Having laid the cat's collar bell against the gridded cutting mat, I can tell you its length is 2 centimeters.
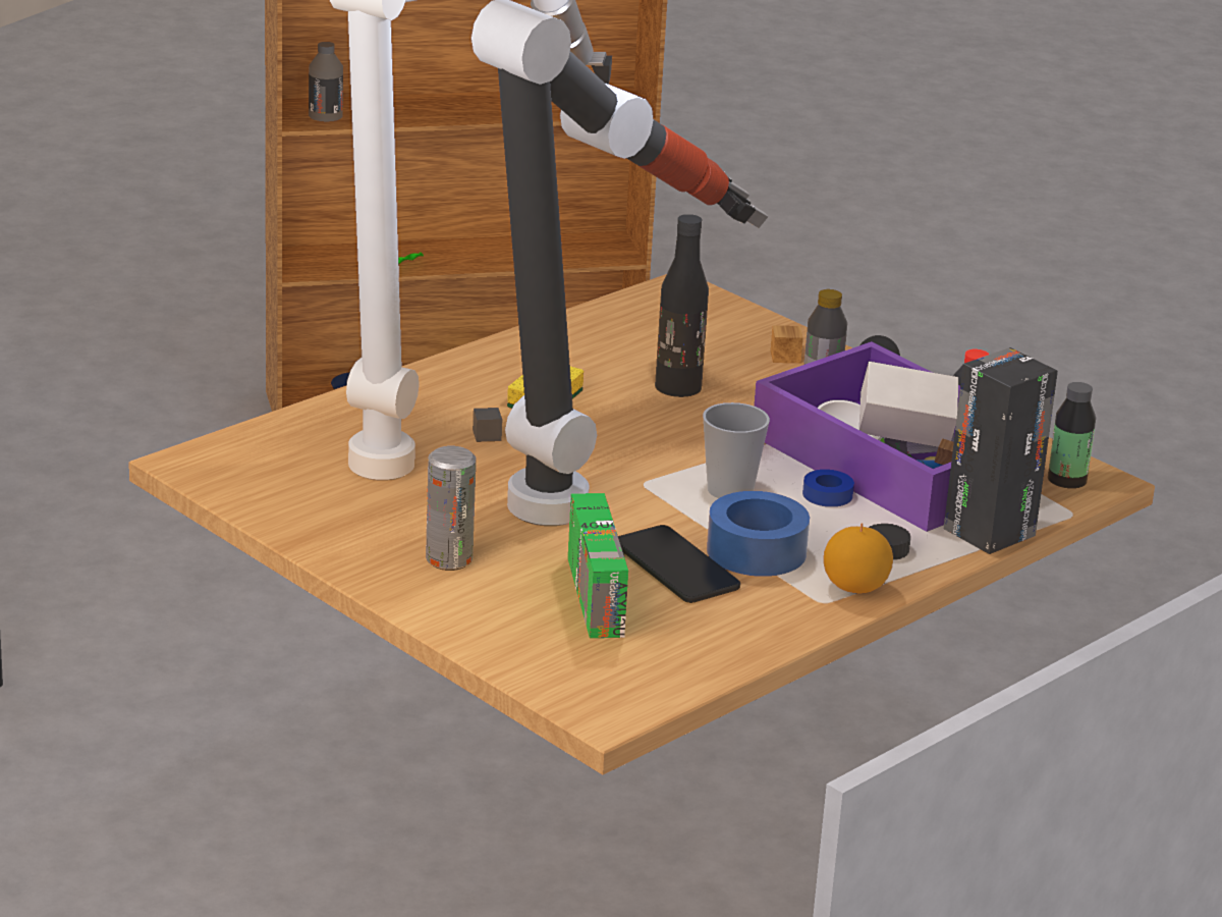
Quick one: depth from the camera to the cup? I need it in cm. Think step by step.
True size ~ 6.8 cm
Edge pixels: (705, 451), (763, 447)
Size in pixels = sqrt((763 - 705)**2 + (451 - 447)**2) = 58 px
Focal length ~ 2920 px
Depth = focal length * true size / size in pixels = 2920 * 6.8 / 58 = 342.3 cm
